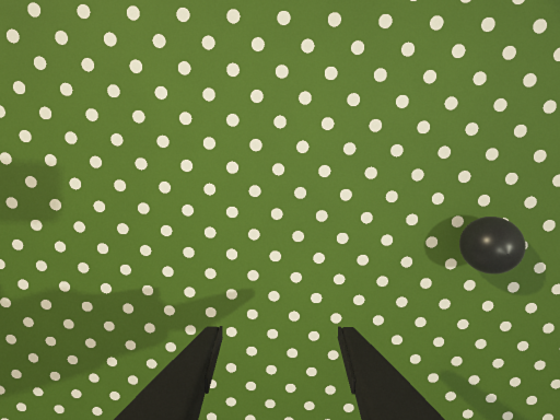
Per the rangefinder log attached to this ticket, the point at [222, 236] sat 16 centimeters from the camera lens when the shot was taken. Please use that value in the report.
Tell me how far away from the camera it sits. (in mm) 160 millimeters
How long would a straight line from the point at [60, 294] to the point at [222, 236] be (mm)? 81 millimeters
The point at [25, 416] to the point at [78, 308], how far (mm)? 69 millimeters
